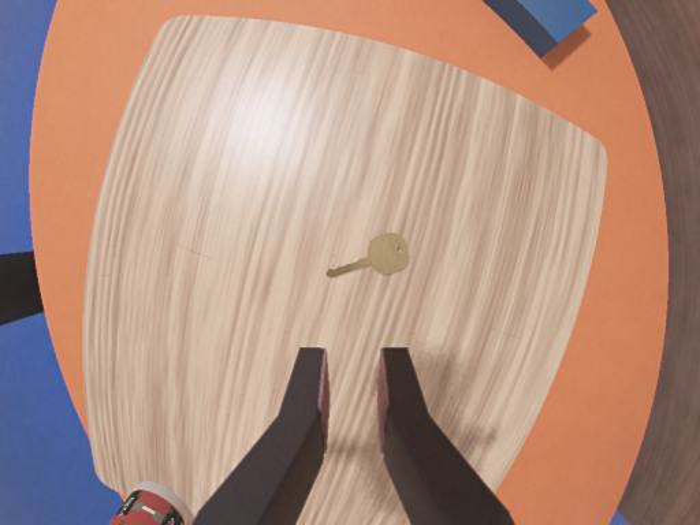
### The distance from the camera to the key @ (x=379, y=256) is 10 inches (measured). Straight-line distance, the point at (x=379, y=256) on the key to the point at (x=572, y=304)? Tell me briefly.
8.2 inches

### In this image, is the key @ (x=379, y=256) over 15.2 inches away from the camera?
nope

